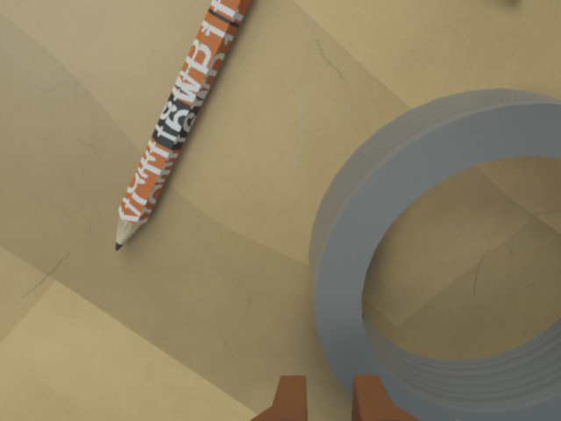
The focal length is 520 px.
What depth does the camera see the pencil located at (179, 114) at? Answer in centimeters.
13.4cm.

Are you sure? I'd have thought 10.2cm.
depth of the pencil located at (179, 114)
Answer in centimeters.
13.4cm.

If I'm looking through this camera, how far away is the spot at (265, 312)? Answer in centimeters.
16.5cm.

